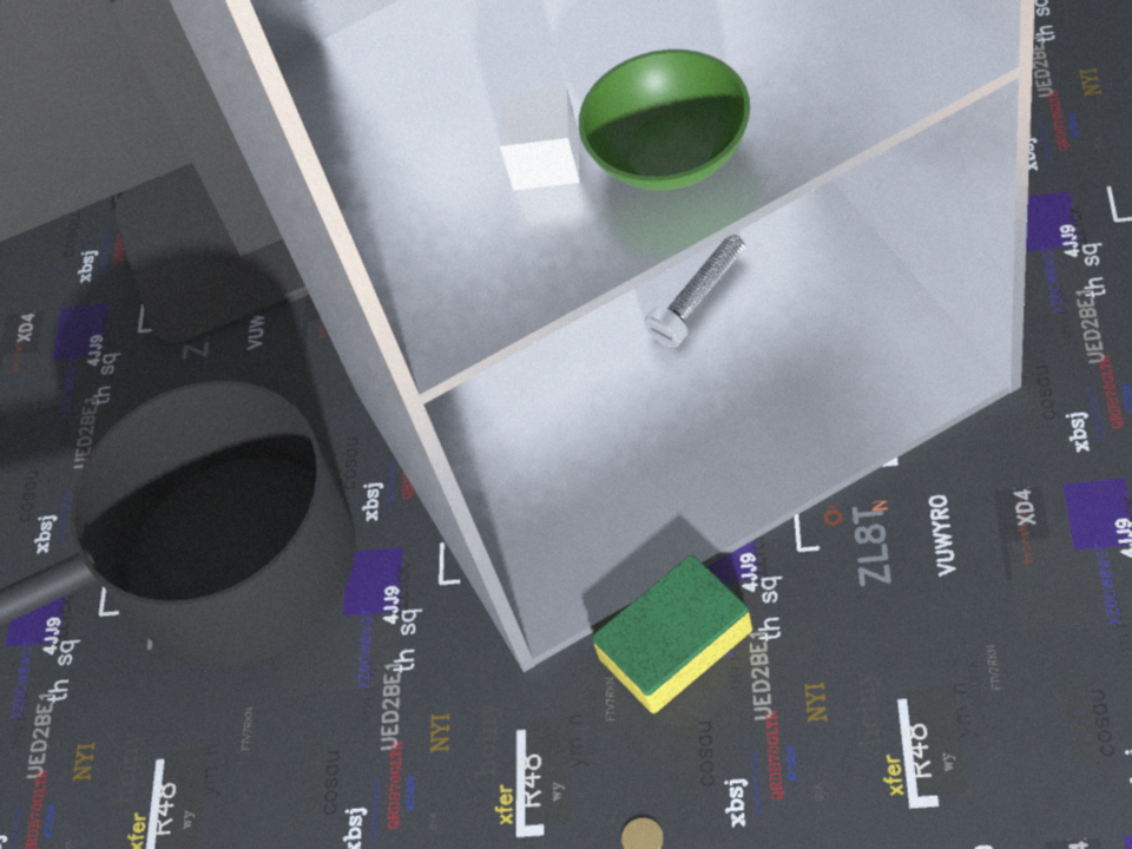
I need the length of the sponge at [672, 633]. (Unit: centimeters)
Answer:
9 cm
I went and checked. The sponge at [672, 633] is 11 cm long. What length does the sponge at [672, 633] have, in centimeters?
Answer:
11 cm
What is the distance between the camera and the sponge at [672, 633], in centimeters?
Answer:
149.7 cm
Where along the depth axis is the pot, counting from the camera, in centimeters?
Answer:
166.8 cm
